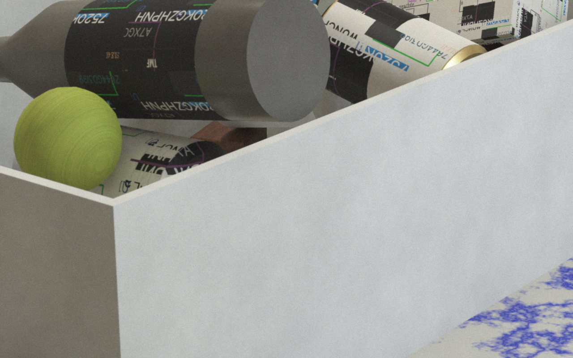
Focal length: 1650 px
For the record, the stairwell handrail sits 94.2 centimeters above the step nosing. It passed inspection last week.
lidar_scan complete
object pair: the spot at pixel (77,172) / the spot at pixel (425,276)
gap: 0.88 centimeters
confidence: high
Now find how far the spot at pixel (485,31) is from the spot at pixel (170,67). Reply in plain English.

Roughly 28.4 centimeters.

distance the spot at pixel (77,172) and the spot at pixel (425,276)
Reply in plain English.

About 22 centimeters, going by the photo. Is 0.88 centimeters a typo?

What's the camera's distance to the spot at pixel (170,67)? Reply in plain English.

Roughly 96.4 centimeters.

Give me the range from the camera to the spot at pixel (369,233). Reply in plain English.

Roughly 94.6 centimeters.

